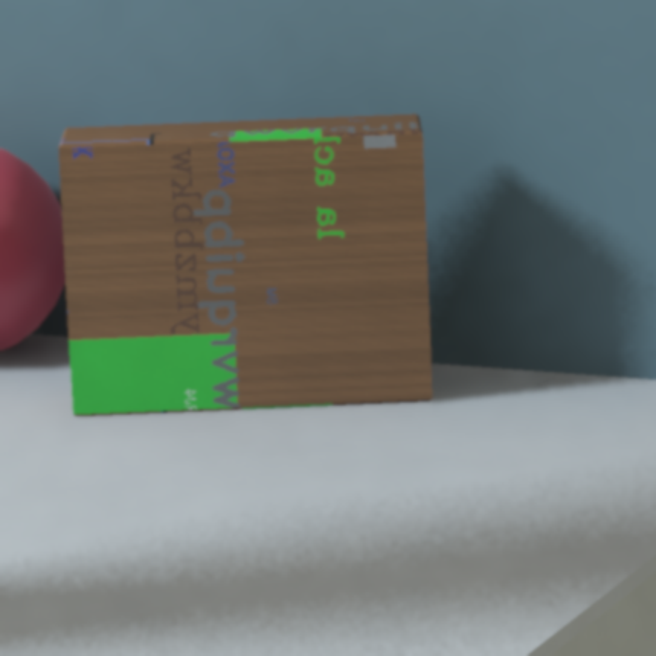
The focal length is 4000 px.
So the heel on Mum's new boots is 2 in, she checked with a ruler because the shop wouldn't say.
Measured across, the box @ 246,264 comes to 3.4 in.
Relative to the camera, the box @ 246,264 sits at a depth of 38.1 in.
